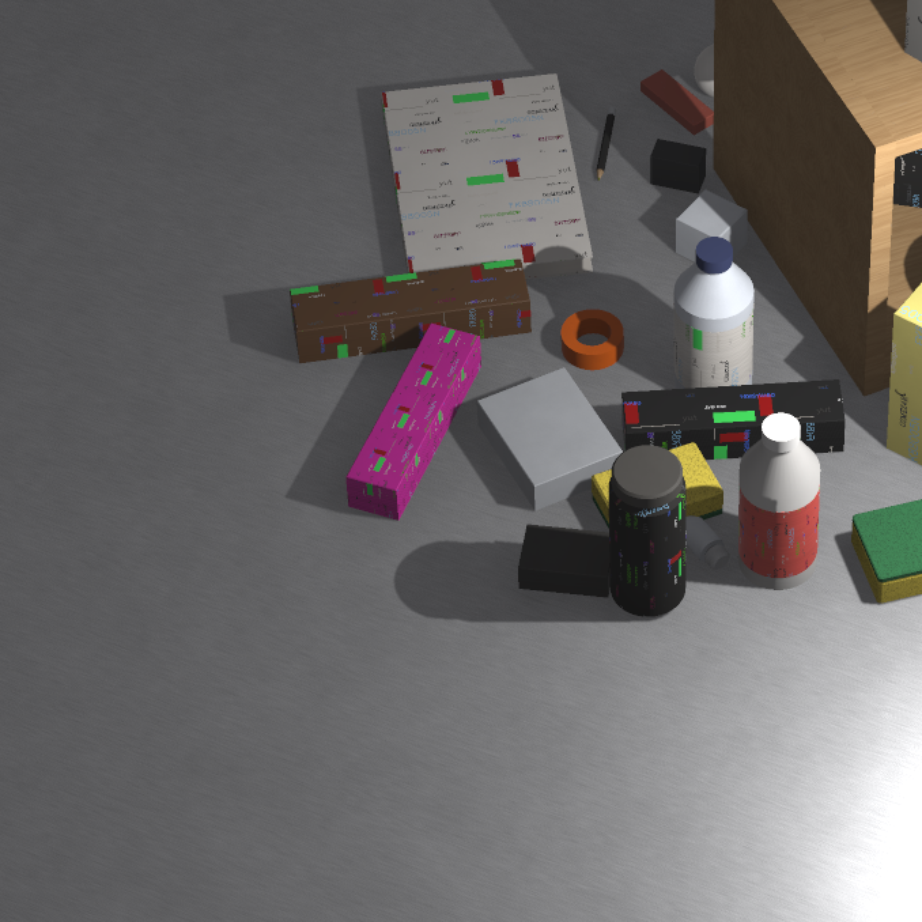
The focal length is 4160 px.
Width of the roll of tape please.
0.05 metres
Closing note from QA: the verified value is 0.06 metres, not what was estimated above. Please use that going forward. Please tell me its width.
0.06 metres
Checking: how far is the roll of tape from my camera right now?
4.06 metres
